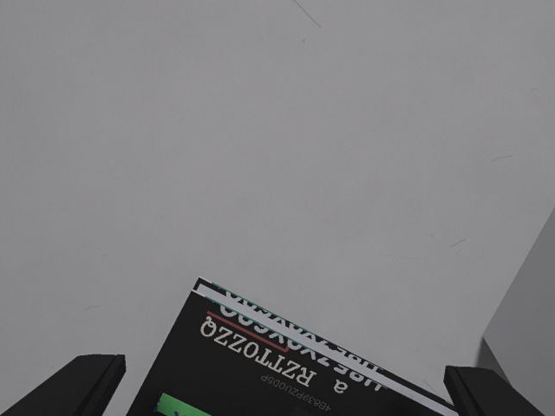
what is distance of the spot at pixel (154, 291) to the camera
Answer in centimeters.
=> 17.2
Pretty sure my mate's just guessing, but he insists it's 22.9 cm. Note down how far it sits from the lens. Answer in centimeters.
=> 17.2
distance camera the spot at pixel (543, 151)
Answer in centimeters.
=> 14.6
